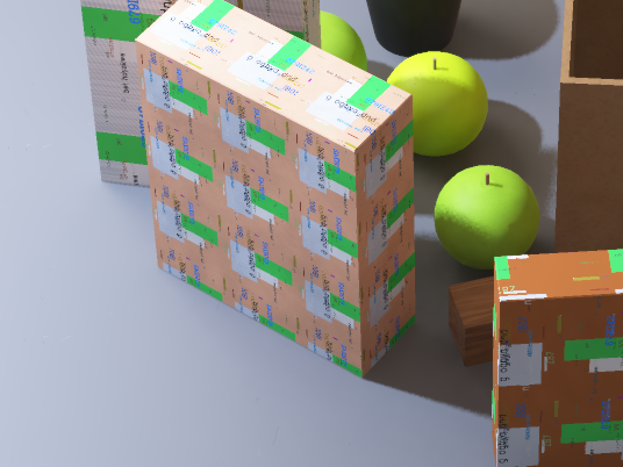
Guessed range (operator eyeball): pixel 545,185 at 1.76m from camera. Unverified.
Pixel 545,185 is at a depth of 2.3m.
